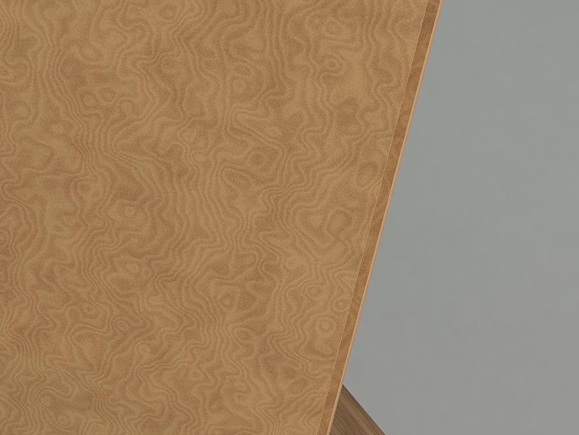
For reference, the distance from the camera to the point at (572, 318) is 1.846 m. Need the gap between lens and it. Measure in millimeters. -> 1846 millimetres
